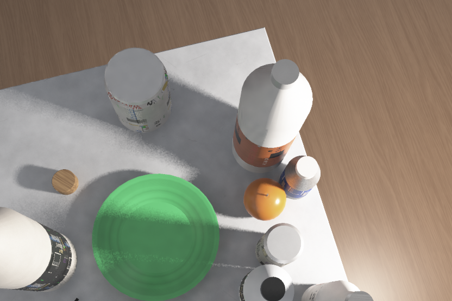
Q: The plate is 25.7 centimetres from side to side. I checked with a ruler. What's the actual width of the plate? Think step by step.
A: Actual span = 25.7 cm (as stated)
There's nothing to calculate: the width is 25.7 cm.
